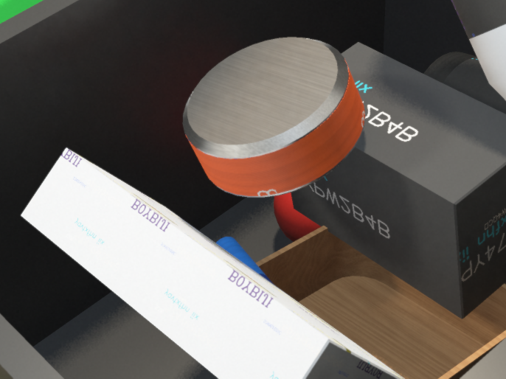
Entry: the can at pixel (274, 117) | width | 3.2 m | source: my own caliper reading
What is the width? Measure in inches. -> Roughly 3.2 in. The 3.2 m figure must have the wrong number or unit.
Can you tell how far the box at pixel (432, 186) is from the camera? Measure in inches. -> roughly 21.9 in
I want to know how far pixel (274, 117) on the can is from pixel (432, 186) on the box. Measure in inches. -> roughly 3.1 in
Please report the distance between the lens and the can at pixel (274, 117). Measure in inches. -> roughly 22 in
